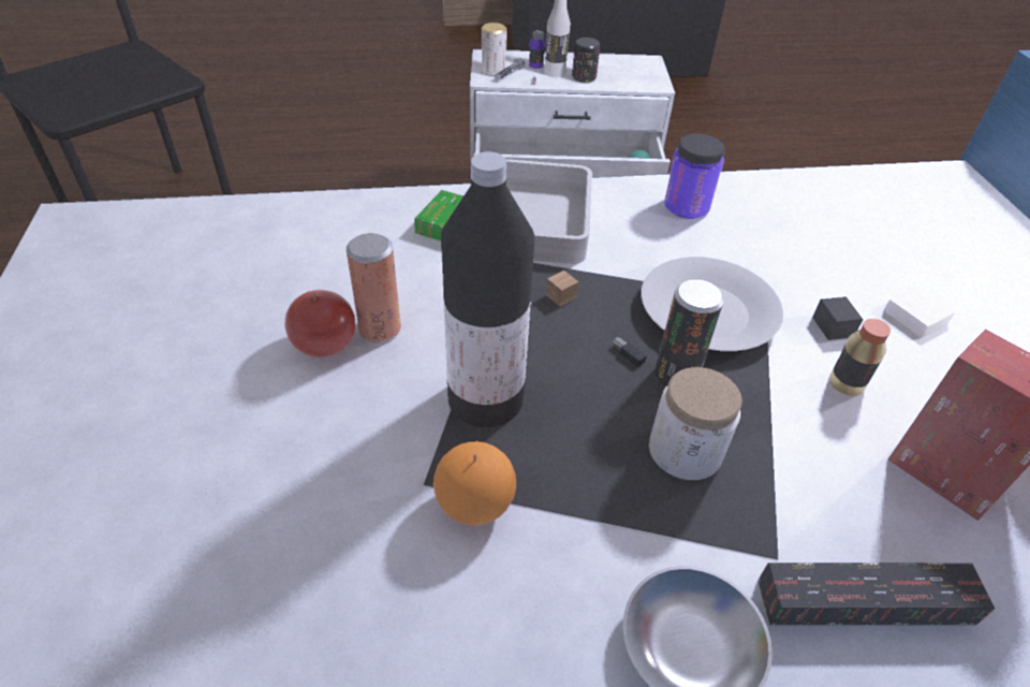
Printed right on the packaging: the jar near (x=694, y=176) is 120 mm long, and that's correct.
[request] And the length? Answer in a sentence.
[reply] It's 120 mm.
